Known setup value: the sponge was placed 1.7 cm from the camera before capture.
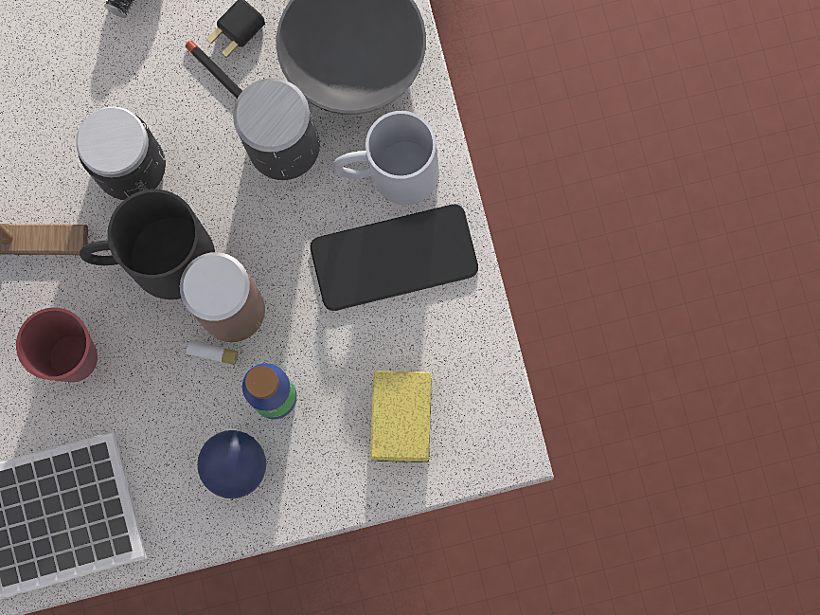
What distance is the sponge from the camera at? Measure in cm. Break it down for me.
1.7 cm can't be right, so I'll go by the picture.
Physical size ≈ 8.8 cm
Endpoints: (399, 460), (402, 371)
Apparent size = sqrt((402 - 399)^2 + (460 - 371)^2) = 89 px
Focal length ≈ 1750 px
Distance = focal length * physical size / apparent size = 1750 * 8.8 / 89 = 173.0 cm
